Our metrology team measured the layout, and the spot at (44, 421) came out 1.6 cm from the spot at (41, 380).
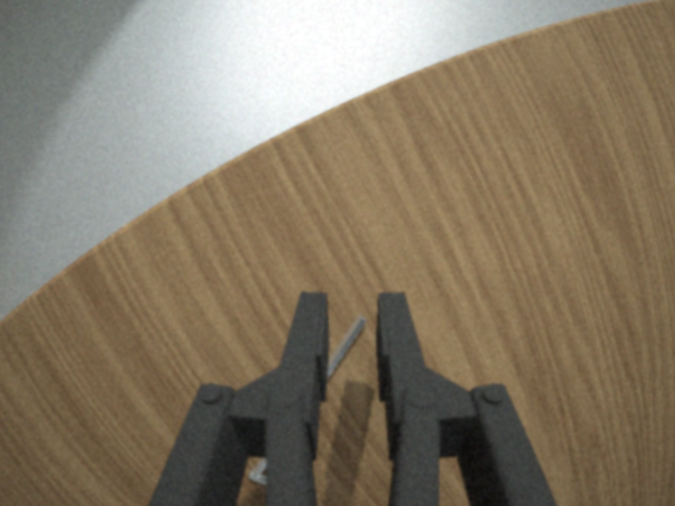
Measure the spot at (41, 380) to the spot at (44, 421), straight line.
1.6 cm
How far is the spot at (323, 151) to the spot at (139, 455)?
10.8 cm
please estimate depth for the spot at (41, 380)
8.7 cm
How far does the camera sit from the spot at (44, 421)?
8.8 cm
